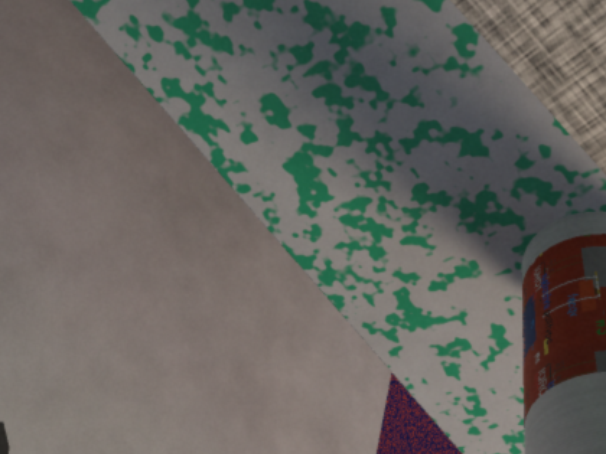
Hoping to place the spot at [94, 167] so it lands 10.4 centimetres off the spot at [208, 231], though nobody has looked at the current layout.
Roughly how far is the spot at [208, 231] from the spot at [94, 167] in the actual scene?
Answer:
Looks like 9 centimetres.
